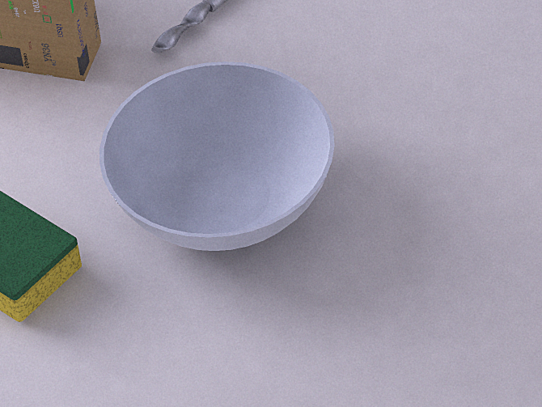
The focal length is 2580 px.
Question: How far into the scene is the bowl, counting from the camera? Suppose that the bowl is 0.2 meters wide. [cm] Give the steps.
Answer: Physical span ≈ 20.0 cm (your figure)
Edge pixels: (99, 156), (332, 156)
Span in the image = 332 - 99 = 233 px
Depth = focal length · physical span / span in the image = 2580 · 20.0 / 233 = 221.5 cm
